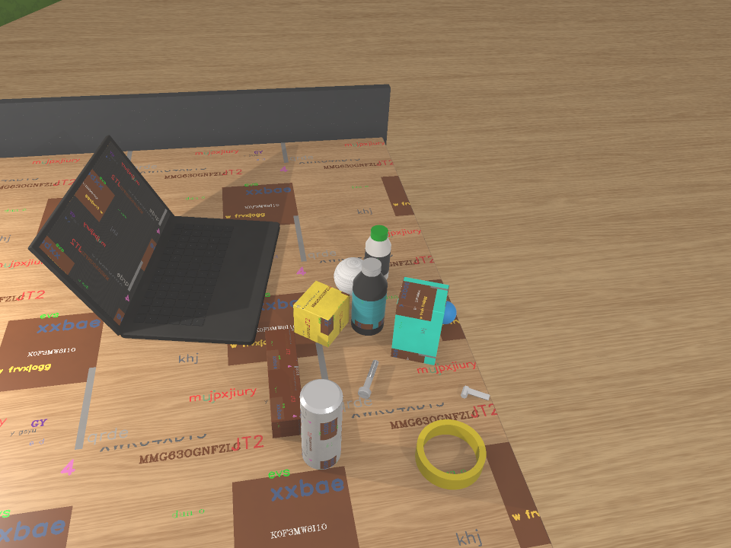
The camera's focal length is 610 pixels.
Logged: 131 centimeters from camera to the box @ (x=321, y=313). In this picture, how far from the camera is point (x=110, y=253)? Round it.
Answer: 138 centimeters
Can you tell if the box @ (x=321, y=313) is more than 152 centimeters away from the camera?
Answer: nope
